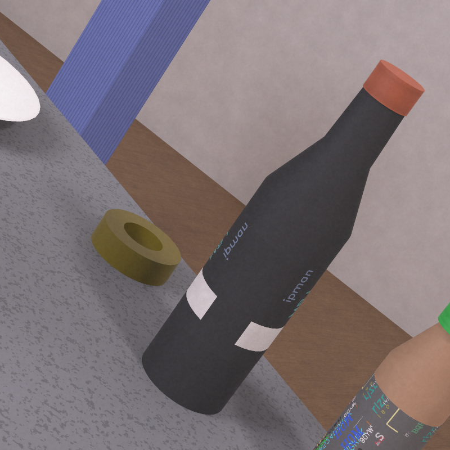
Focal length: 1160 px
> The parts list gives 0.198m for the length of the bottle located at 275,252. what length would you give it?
0.198m.
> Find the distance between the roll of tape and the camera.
0.675m.
